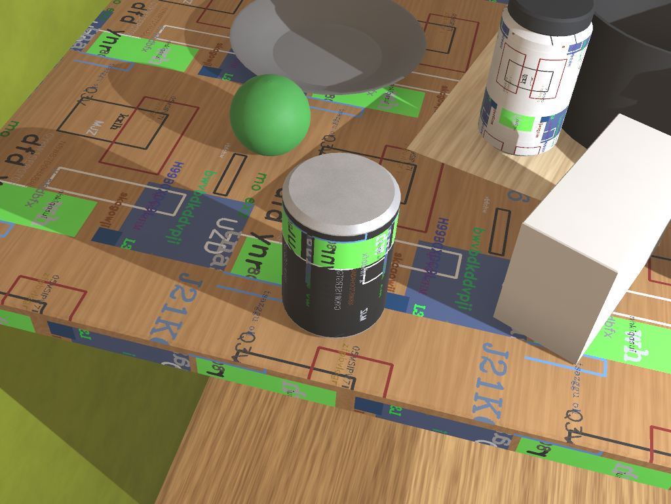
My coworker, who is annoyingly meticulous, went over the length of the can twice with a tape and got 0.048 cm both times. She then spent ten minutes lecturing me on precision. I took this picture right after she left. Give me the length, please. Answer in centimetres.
It looks closer to 12.5 cm, so I'd double-check that 0.048 cm.
